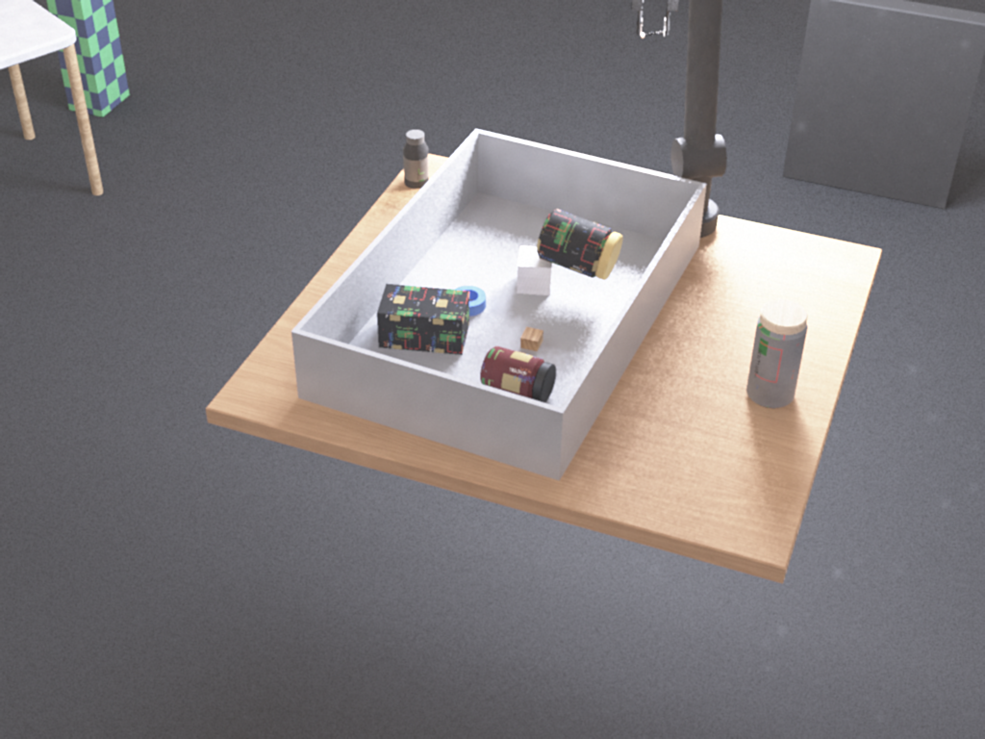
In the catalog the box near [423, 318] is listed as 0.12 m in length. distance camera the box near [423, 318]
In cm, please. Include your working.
Actual size = 12.0 cm (your figure)
Edge pixels: (377, 315), (469, 322)
Apparent size = √((469 − 377)² + (322 − 315)²) = 92 px
Focal length ≈ 1410 px
Distance from the camera = focal length × actual size ÷ apparent size = 1410 × 12.0 ÷ 92 = 183.9 cm
